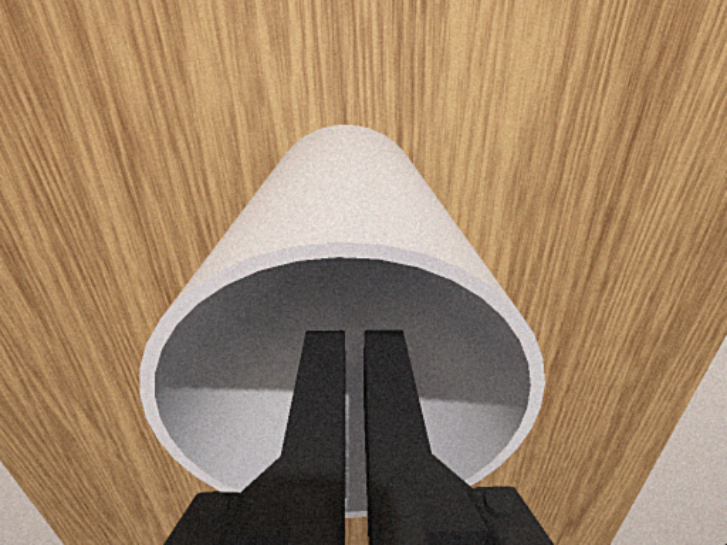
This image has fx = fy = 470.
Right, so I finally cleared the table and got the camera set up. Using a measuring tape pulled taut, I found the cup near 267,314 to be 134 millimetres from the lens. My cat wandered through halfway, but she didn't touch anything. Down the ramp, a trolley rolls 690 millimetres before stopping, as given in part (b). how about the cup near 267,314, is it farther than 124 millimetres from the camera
yes
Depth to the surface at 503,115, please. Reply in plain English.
148 millimetres.
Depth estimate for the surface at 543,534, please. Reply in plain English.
That's 58 millimetres.
